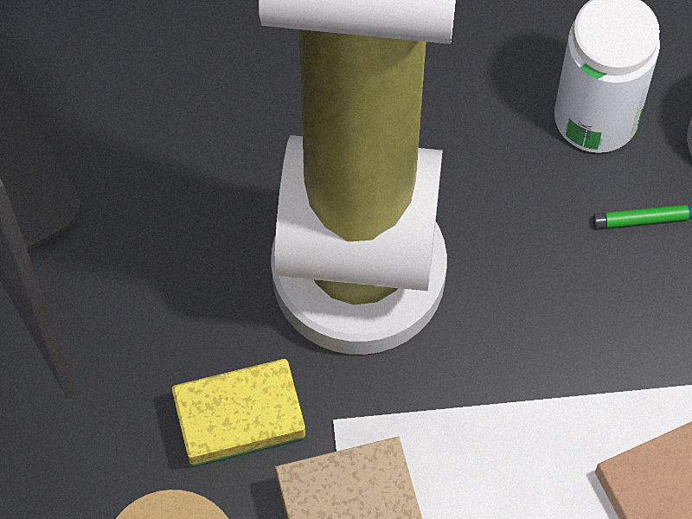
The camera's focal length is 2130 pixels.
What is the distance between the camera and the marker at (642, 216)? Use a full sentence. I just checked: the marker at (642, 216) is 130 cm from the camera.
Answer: The z-distance from the camera to the marker at (642, 216) is 130 cm.
